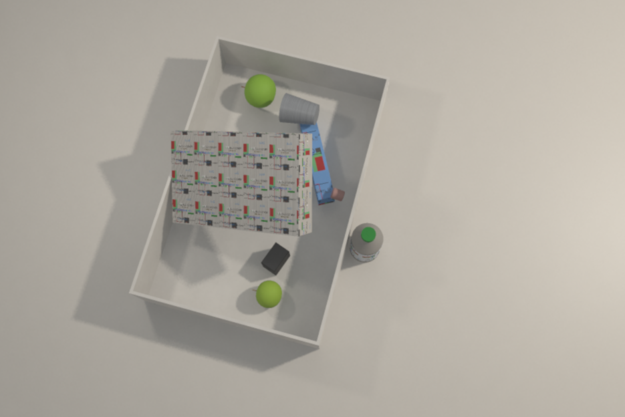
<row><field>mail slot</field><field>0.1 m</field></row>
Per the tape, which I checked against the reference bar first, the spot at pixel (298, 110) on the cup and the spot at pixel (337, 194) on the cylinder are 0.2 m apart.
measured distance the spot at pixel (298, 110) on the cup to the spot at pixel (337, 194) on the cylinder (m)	0.2
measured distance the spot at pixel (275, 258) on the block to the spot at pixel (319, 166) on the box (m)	0.2
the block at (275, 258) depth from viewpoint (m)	1.4
